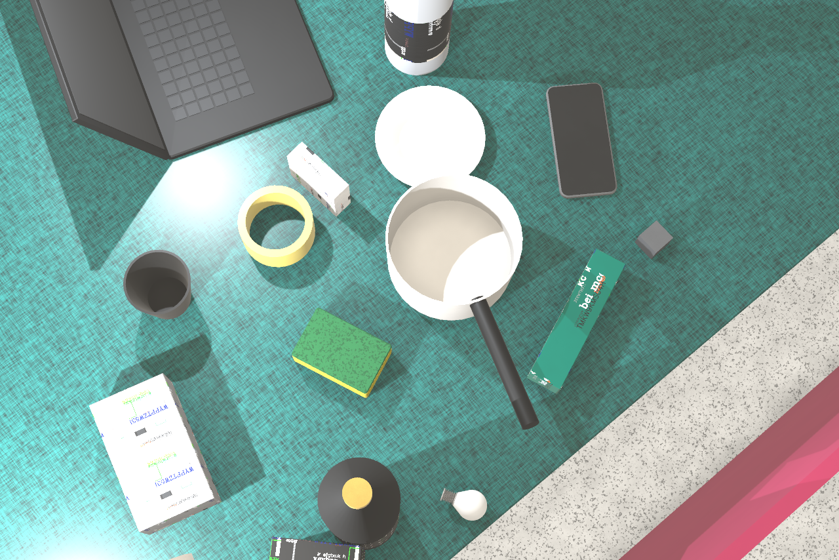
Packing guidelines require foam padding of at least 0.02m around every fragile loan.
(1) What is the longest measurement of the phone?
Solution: The true length of the phone, not its pixel size, is 0.16m.
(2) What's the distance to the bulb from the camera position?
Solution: The distance from the camera to the bulb is 1.49m.
